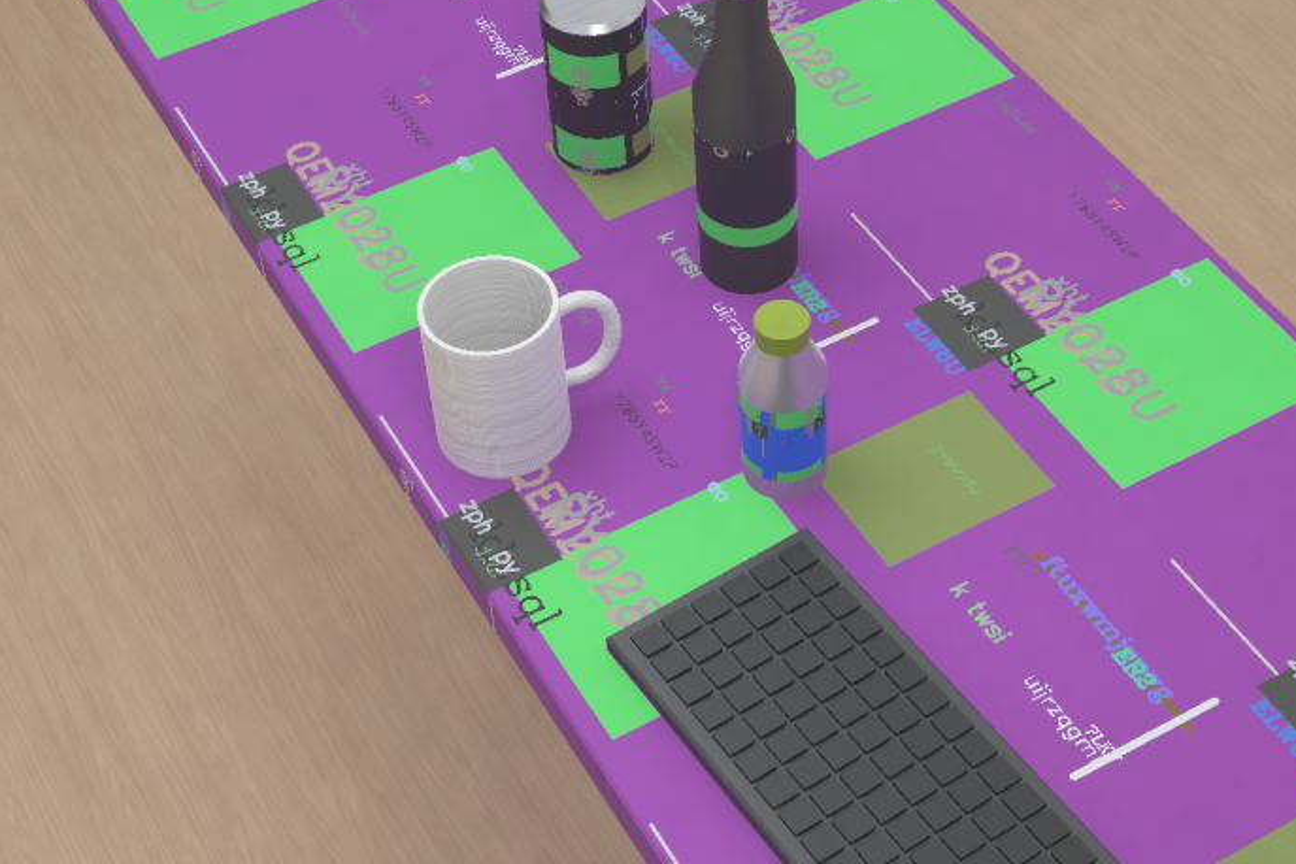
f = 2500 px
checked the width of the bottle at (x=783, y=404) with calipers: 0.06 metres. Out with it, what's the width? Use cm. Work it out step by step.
True size ≈ 6.0 cm (as stated)
No estimate is needed, so the answer is 6.0 cm.
